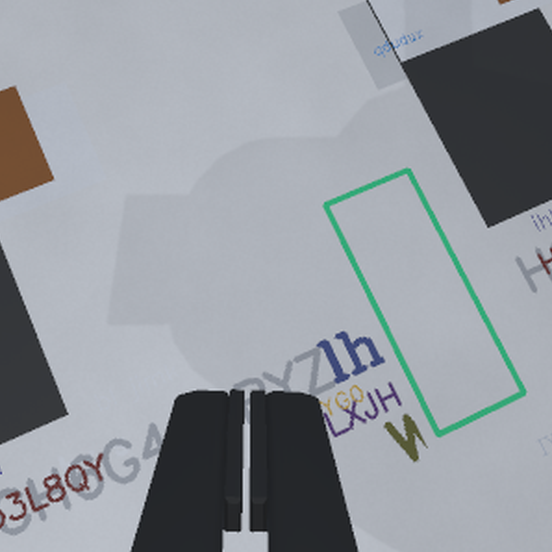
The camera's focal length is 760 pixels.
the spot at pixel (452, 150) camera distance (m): 0.188
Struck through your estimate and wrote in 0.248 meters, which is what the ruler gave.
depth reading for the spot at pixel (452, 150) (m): 0.248
